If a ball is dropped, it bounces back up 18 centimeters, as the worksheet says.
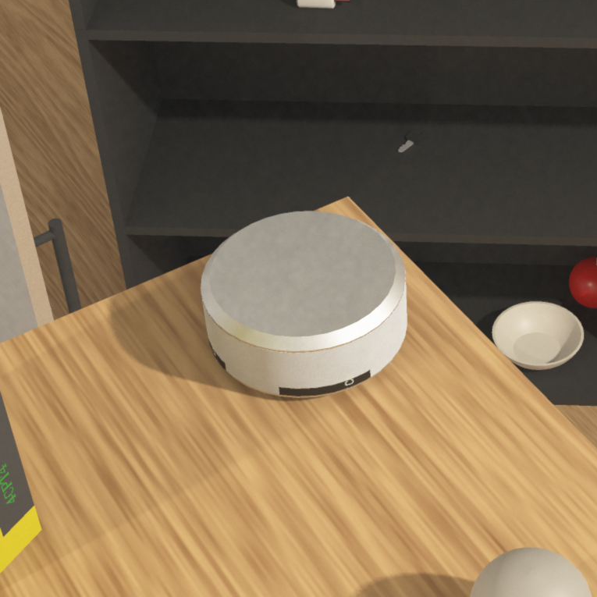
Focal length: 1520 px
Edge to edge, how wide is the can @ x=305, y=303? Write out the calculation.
Depth ≈ 61.9 cm
Edge pixels: (204, 309), (406, 299)
Size in the image = sqrt((406 - 204)^2 + (309 - 299)^2) = 202 px
Physical size = depth * size in the image / focal length = 61.9 * 202 / 1520 = 8.2 cm
